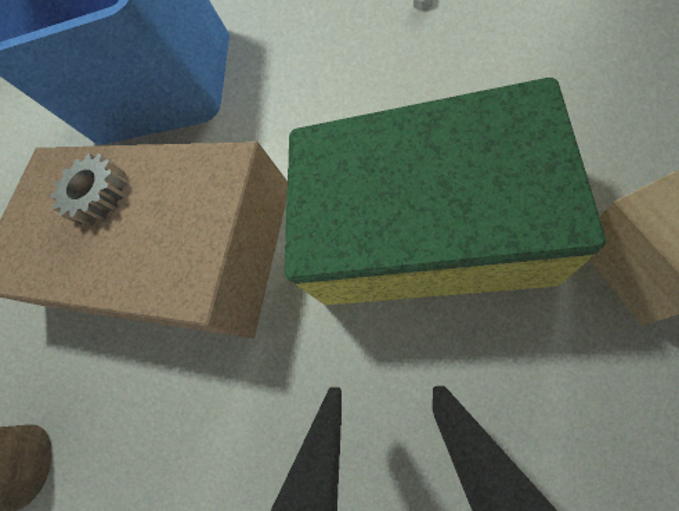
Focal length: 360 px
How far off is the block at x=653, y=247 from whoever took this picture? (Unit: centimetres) Close to 10 cm.
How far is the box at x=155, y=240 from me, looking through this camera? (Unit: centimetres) It's 14 cm away.
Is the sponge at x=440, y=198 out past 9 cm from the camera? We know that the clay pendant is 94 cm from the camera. yes
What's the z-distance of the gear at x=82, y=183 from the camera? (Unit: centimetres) I'd estimate 16 cm.
